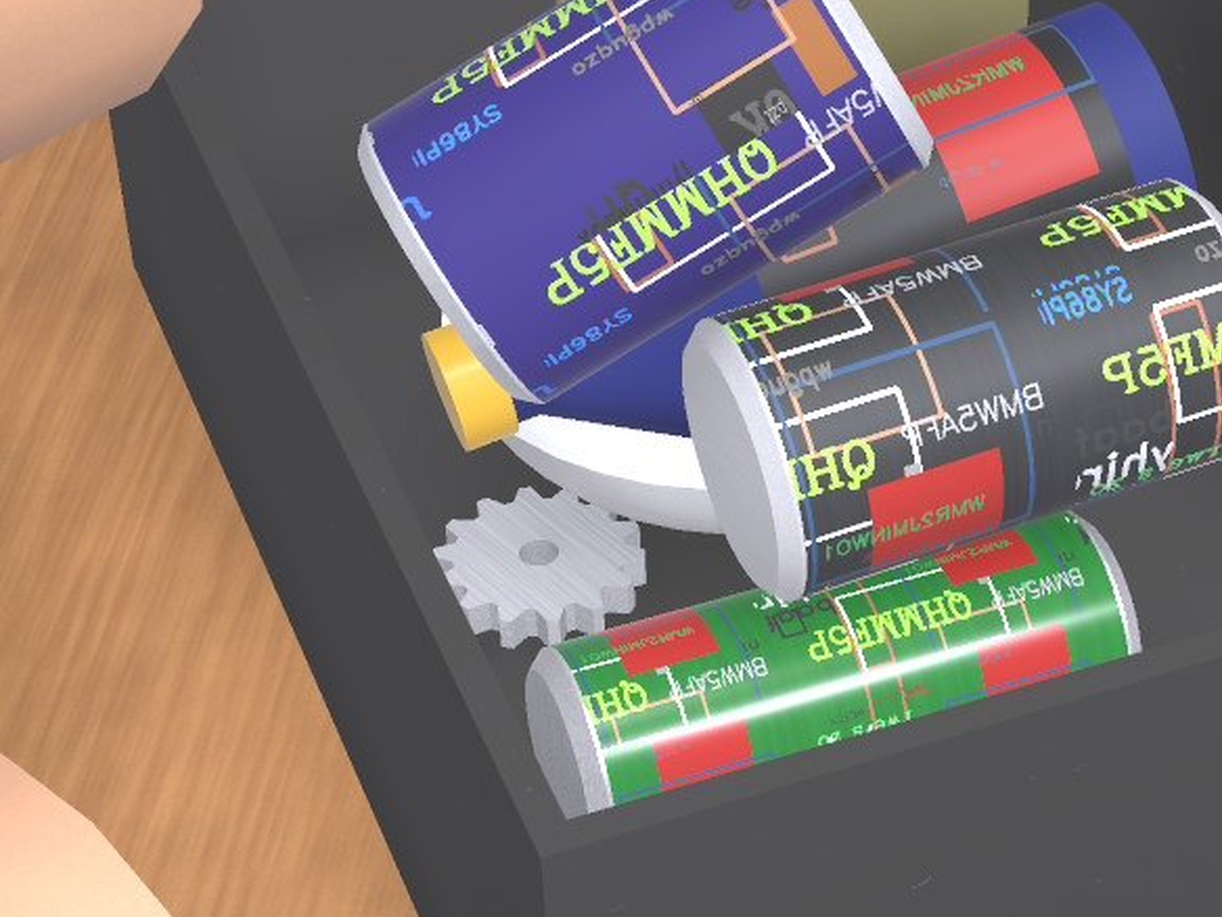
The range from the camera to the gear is 34.7 in.
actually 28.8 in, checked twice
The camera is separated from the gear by 28.8 in.
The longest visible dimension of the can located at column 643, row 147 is 3.5 in.
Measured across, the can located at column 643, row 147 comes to 2.3 in.
